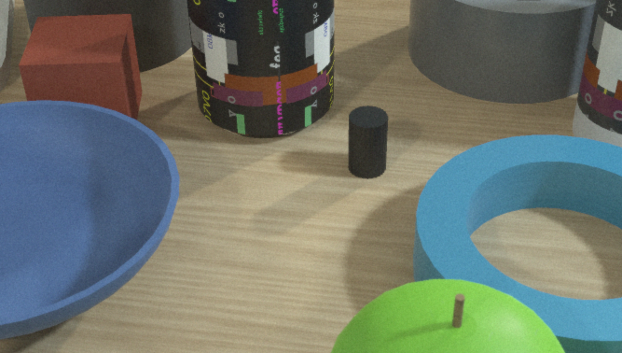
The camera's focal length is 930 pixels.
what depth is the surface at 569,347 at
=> about 29.9cm
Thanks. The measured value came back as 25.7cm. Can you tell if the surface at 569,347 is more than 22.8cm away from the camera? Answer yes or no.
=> yes
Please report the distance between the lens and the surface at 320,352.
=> about 27.9cm
